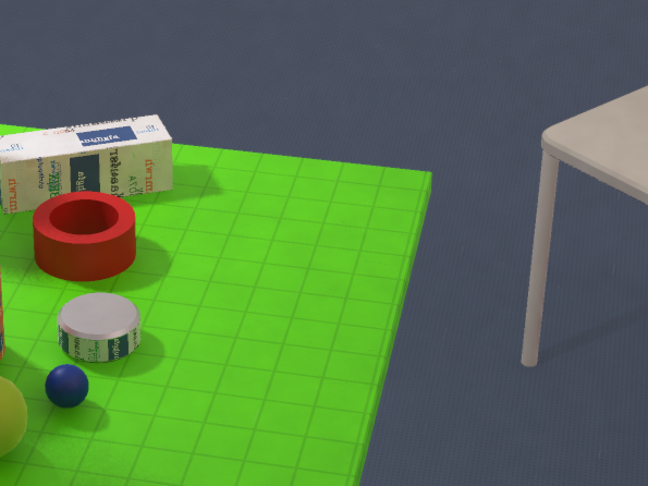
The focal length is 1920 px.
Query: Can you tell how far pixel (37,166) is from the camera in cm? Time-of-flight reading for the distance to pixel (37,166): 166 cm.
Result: 166 cm
